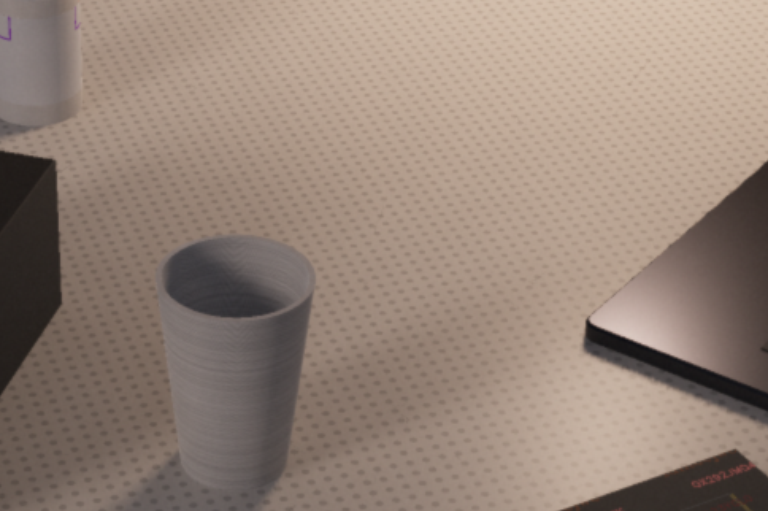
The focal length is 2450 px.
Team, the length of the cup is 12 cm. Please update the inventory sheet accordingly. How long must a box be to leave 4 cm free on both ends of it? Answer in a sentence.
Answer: That comes to 20 cm.
